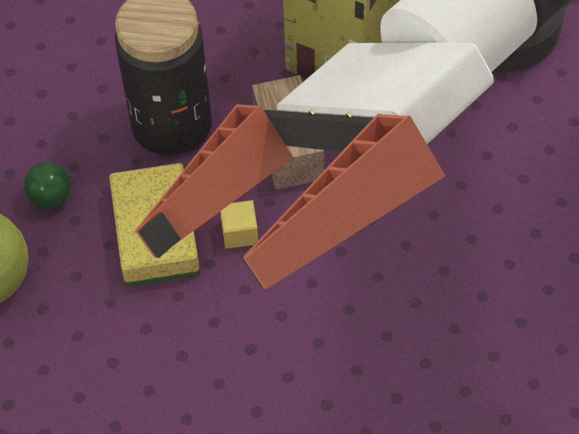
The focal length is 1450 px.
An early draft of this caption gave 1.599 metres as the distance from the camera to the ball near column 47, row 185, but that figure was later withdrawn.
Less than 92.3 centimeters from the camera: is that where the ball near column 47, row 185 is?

No

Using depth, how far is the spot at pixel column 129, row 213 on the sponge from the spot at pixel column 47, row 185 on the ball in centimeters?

Roughly 6.8 centimeters

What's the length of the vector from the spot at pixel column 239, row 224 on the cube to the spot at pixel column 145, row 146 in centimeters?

Roughly 11.6 centimeters

